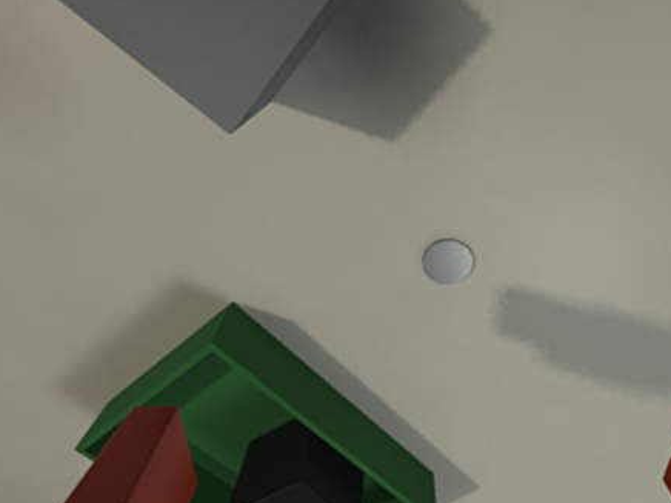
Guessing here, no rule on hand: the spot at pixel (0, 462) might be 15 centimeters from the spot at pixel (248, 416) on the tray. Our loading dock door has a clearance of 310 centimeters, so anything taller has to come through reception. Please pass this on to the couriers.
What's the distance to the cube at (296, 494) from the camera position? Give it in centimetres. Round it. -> 21 centimeters
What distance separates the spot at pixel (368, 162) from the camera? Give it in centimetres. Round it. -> 19 centimeters
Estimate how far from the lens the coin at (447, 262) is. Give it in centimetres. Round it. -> 20 centimeters
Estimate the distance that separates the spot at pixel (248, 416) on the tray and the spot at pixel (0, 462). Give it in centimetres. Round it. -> 14 centimeters
